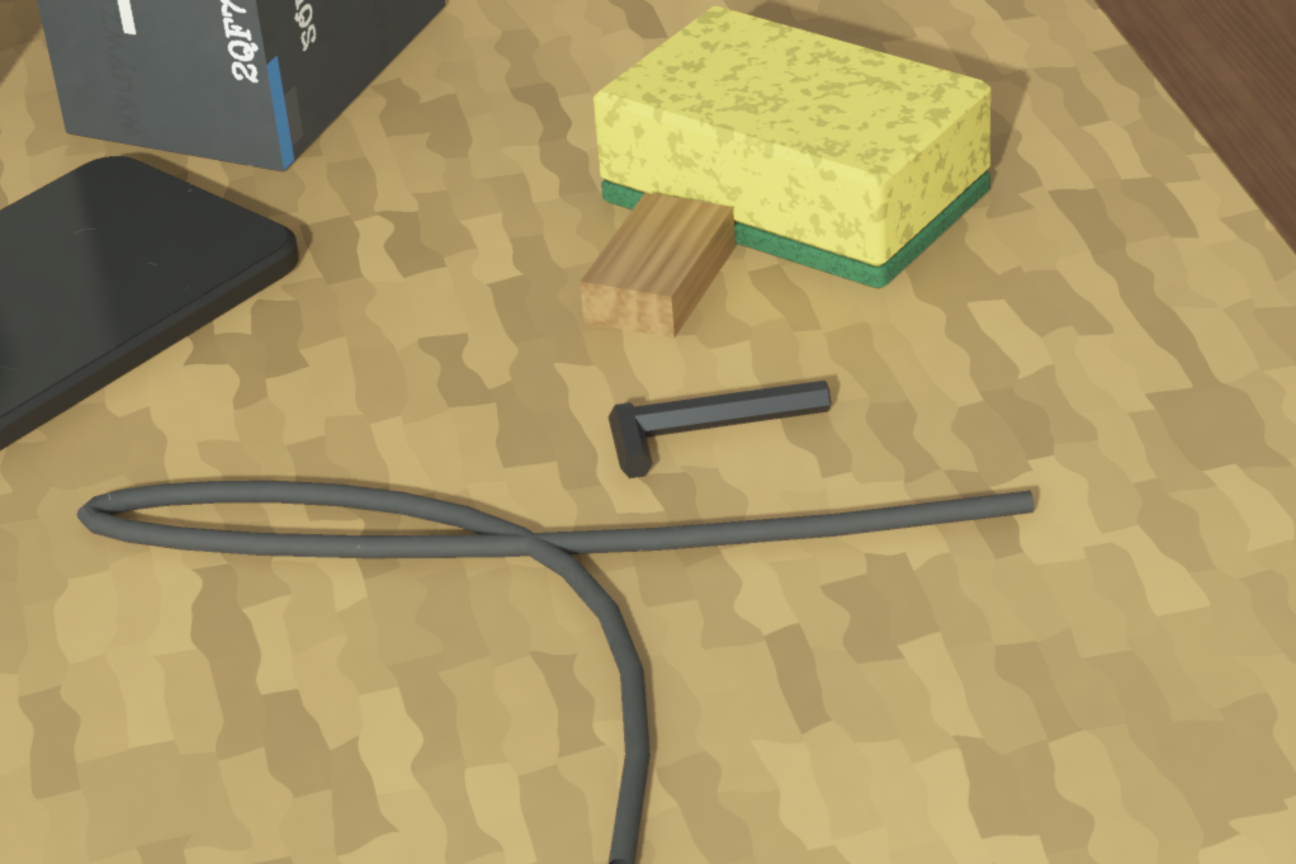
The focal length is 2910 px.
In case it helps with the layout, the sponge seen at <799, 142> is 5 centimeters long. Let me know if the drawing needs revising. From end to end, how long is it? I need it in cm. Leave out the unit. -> 5
